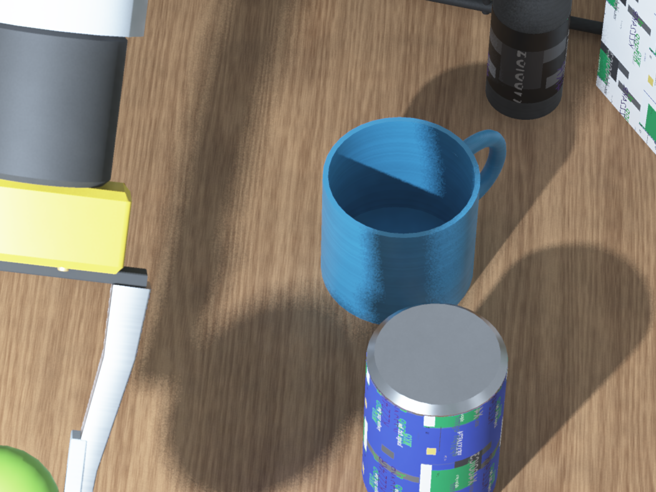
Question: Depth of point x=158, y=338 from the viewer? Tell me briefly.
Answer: The depth is 1.8 meters.

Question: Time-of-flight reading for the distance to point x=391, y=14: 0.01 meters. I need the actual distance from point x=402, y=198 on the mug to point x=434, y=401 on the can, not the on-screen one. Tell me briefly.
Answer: About 0.24 meters.

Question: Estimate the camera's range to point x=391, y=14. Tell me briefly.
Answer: 0.01 meters can't be right. It looks like about 1.96 meters.

